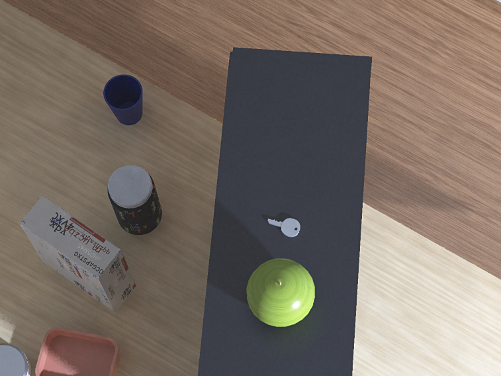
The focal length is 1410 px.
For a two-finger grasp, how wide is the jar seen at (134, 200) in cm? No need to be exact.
7 cm.
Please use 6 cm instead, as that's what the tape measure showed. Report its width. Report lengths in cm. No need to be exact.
6 cm.
